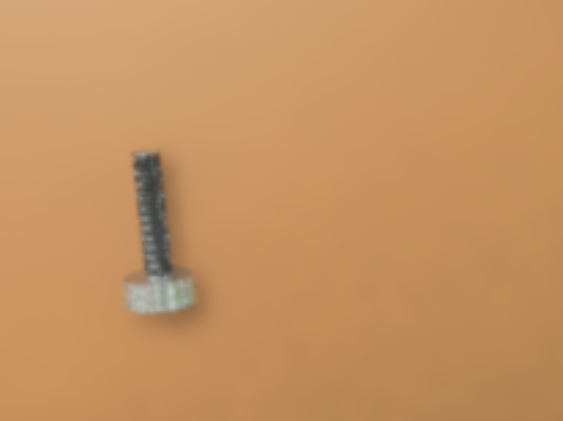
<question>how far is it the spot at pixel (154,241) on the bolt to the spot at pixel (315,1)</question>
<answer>Straight line: 5.6 cm.</answer>
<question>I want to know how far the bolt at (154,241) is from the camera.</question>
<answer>Its depth is about 20.4 cm.</answer>
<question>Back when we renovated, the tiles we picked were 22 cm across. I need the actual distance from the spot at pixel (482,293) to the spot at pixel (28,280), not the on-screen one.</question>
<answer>I get 9.3 cm.</answer>
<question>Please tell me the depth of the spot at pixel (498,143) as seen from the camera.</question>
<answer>Depth: 21.4 cm.</answer>
